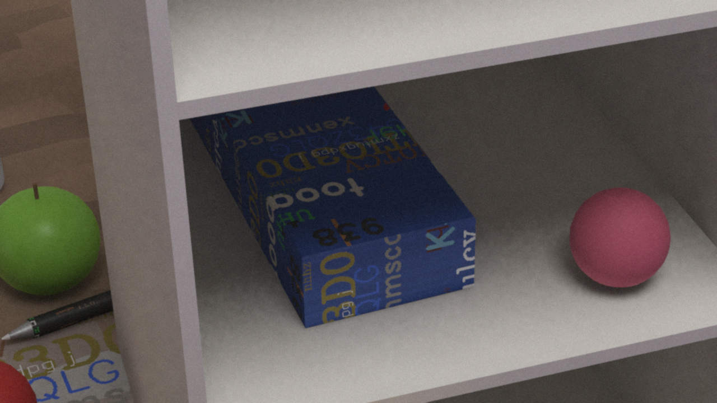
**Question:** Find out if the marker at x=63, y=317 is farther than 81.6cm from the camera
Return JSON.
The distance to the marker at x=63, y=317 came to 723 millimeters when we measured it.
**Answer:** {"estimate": false}

